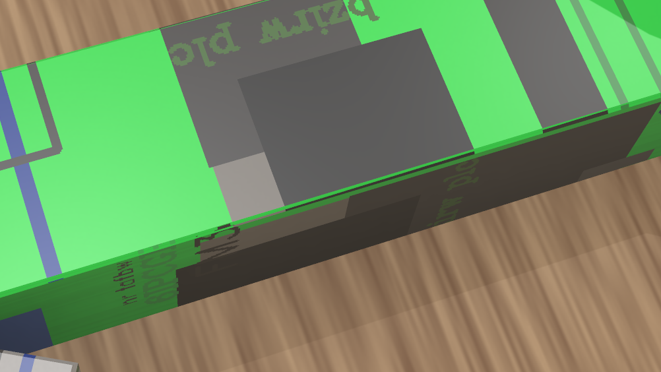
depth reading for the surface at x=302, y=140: 11 in
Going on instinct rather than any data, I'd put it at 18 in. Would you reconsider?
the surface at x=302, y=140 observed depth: 11 in
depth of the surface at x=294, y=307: 12 in
